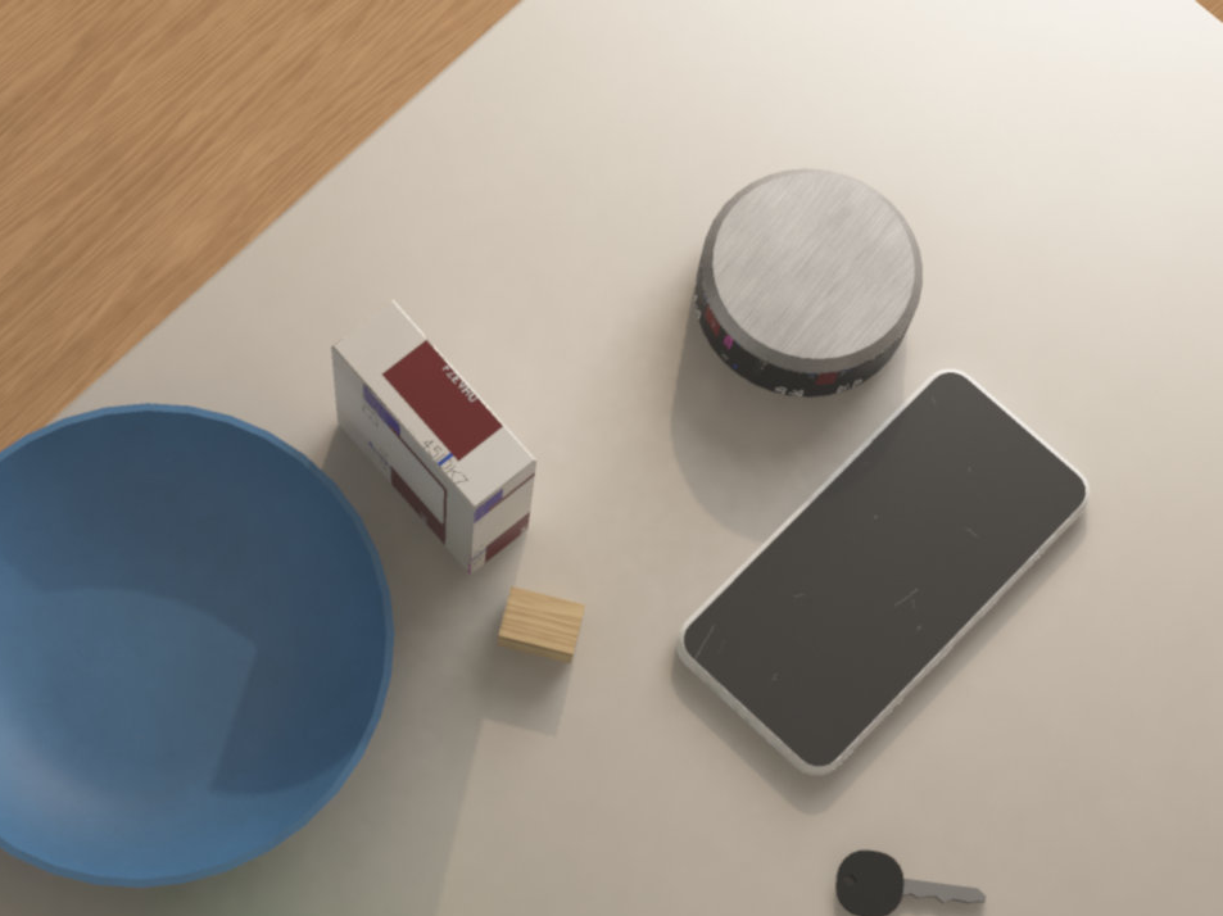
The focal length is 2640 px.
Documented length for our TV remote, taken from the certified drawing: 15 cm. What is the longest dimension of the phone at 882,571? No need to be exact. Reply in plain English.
The span of the phone at 882,571 along its longest direction is 16 cm.
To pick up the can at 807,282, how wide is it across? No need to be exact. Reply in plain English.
Width-wise, the can at 807,282 comes in at 8 cm.
